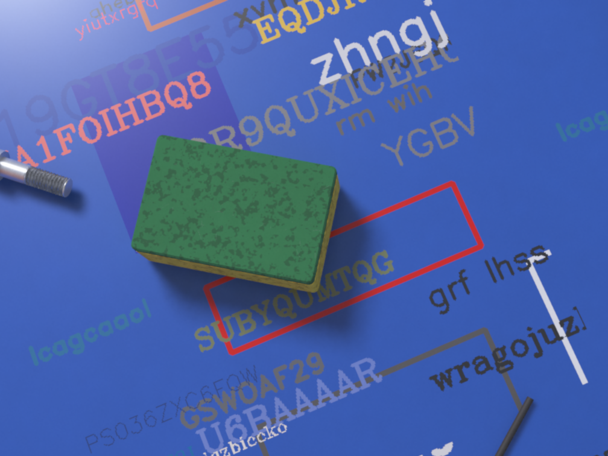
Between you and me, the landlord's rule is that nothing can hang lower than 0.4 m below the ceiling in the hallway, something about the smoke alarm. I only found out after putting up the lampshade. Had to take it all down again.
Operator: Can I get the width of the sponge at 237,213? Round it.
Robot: 0.07 m
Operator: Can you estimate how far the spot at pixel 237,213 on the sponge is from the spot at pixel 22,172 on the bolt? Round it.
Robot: 0.14 m
